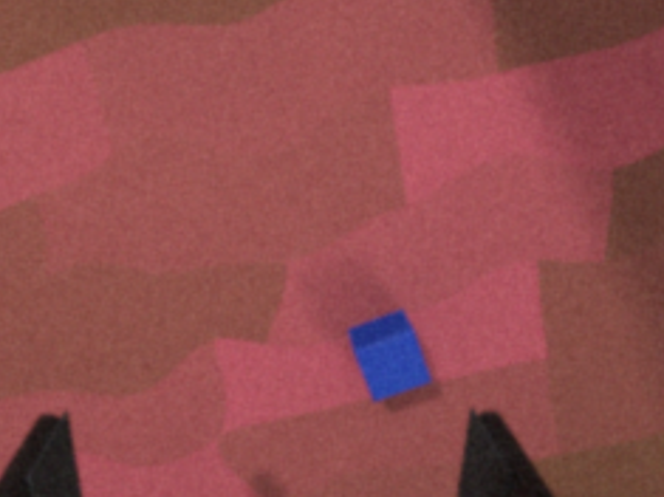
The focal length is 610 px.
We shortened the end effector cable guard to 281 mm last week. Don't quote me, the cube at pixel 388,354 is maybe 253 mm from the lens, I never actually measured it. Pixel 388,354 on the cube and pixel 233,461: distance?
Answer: About 85 mm
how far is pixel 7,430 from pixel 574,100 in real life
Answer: About 239 mm
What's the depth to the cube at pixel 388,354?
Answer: About 210 mm
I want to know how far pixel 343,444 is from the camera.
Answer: About 243 mm
